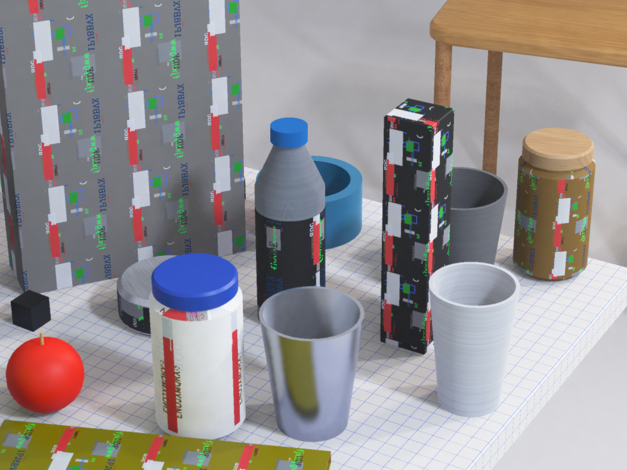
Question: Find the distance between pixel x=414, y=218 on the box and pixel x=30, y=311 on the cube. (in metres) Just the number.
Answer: 0.33

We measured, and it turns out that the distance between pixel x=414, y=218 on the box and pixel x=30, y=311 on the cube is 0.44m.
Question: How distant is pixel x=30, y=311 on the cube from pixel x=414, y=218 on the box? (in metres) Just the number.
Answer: 0.44

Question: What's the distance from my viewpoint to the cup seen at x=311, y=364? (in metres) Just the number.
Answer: 1.61

